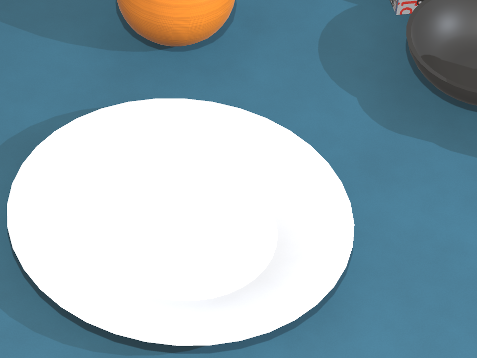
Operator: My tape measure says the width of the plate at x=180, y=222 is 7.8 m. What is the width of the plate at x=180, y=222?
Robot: That 7.8 m doesn't fit this picture. I'd estimate 7.8 inches.
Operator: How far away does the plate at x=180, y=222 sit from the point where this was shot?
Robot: It's 46.4 inches away.
